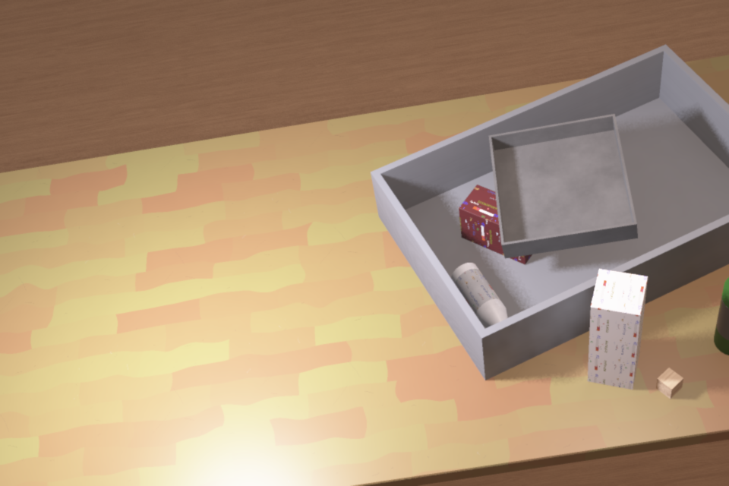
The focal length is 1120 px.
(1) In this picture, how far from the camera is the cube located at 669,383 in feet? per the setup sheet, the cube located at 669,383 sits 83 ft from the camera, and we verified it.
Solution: Roughly 5.6 ft. The 83 ft figure must have the wrong number or unit.
